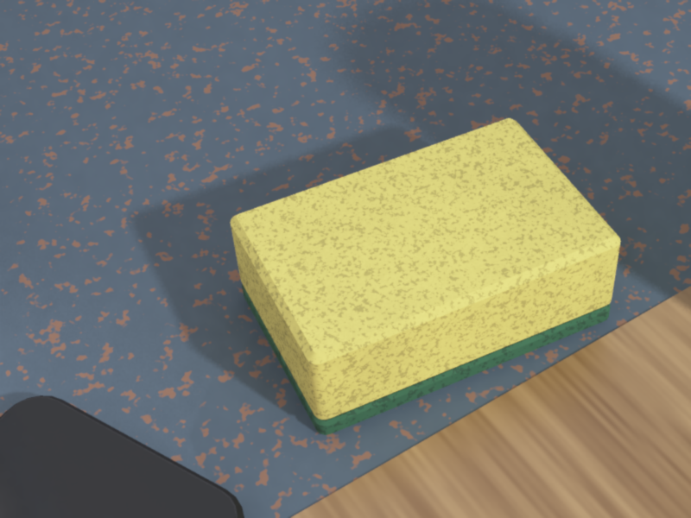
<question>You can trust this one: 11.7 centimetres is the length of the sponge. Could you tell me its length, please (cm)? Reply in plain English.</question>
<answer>That's given as 11.7 centimetres.</answer>
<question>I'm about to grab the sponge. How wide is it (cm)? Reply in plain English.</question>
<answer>7.9 centimetres wide.</answer>
